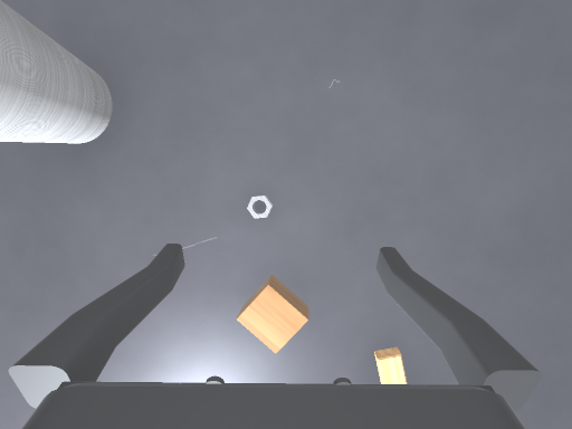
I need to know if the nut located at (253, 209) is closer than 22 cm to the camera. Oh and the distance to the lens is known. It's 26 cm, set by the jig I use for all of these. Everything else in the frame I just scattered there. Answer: No.
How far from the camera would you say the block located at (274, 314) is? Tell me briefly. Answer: 25 cm.
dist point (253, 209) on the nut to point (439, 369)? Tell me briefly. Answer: Straight line: 23.6 cm.
